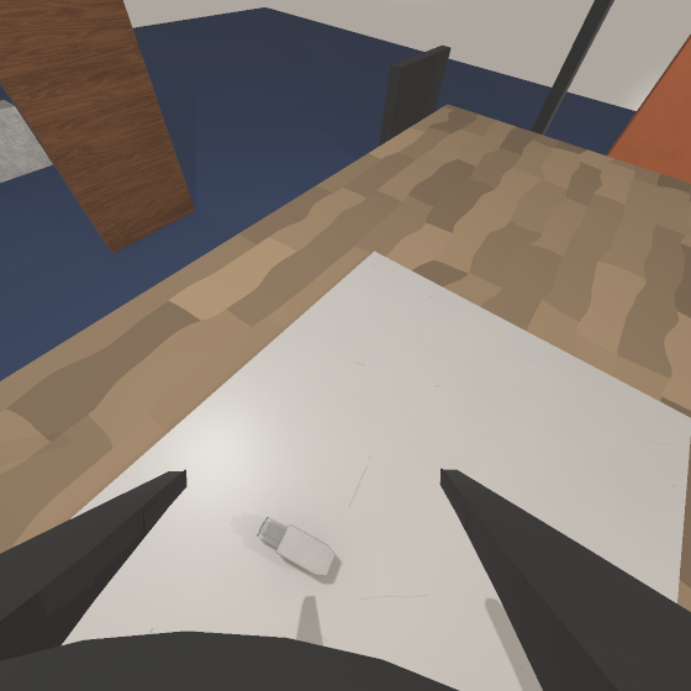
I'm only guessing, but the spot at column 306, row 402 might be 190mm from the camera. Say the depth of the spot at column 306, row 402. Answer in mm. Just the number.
252
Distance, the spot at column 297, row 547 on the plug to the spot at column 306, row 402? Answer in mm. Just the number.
98
